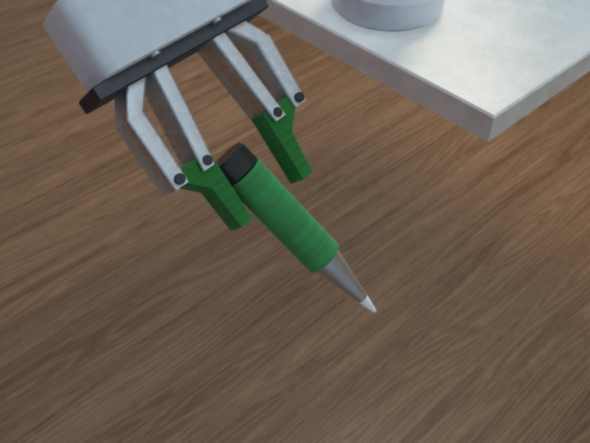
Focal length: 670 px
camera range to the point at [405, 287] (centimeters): 147.2
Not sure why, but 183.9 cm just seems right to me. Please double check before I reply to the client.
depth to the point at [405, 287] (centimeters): 147.2
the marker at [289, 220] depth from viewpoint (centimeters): 29.6
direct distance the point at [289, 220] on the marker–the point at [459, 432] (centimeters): 105.3
